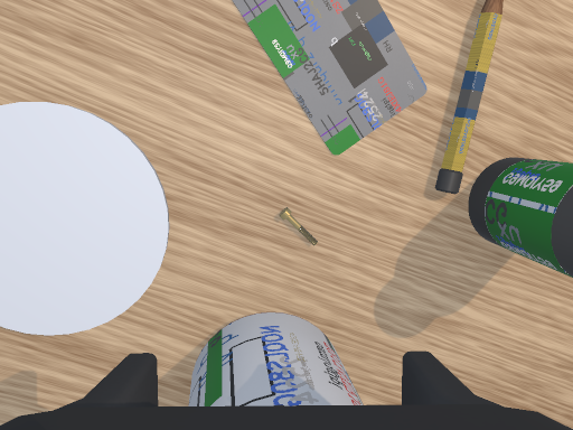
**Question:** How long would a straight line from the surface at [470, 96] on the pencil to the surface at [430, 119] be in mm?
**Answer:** 20

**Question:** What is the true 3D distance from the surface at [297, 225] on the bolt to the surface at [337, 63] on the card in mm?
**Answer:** 76

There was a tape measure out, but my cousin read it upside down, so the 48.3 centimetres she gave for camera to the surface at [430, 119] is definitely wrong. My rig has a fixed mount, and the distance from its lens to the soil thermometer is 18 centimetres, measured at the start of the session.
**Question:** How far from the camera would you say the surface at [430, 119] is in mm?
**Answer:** 219

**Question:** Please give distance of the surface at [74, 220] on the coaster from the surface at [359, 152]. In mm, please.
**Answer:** 132

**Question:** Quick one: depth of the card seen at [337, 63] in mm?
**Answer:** 208

